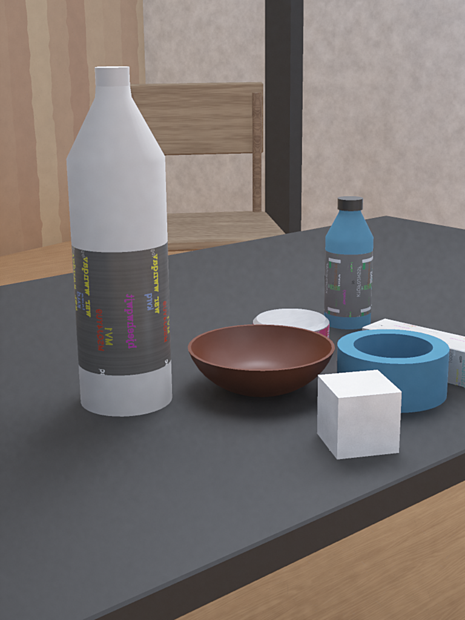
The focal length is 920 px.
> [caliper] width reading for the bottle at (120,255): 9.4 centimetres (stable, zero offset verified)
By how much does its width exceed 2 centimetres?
7.4 centimetres
